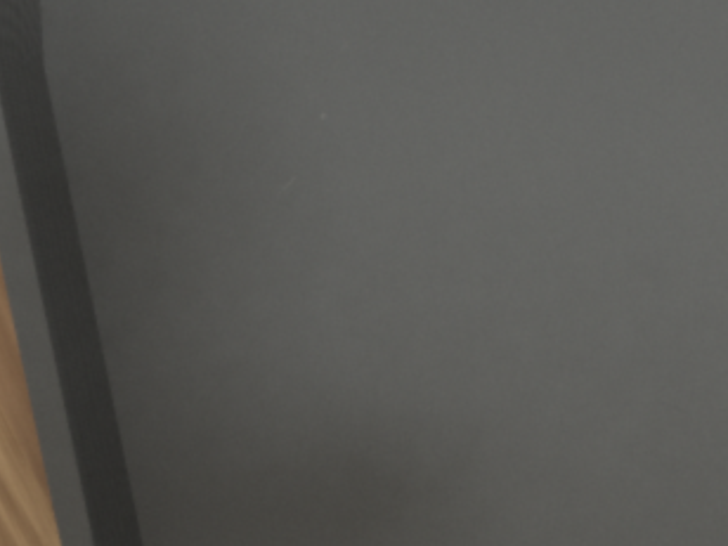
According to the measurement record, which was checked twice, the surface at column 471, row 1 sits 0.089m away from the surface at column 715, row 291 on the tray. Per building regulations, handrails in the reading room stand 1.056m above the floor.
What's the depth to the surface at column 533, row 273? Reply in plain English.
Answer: The camera is 0.249m from the surface at column 533, row 273.
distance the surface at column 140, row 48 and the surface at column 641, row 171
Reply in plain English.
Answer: I get 0.122m.
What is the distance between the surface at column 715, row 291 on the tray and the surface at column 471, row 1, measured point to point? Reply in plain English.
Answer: It's 0.089m.
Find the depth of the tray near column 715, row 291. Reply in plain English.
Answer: Depth: 0.246m.
